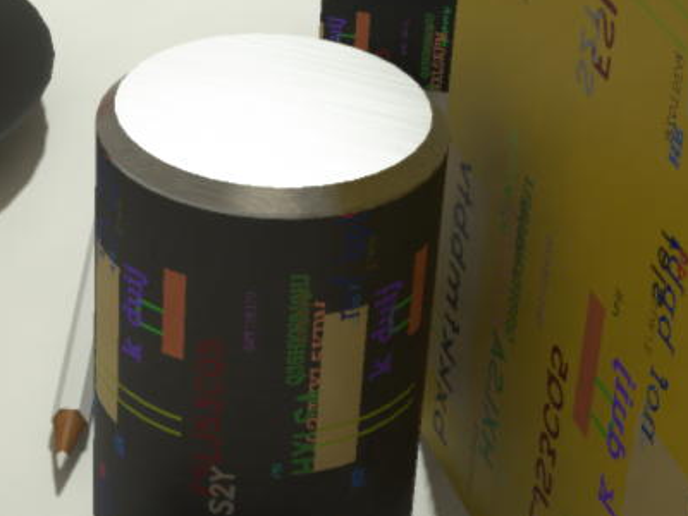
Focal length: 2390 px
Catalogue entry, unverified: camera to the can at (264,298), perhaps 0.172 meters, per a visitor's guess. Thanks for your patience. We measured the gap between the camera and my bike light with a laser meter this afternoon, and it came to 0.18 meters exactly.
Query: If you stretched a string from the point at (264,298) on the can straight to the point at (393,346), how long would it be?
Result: 0.035 meters.
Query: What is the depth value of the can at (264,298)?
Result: 0.479 meters.
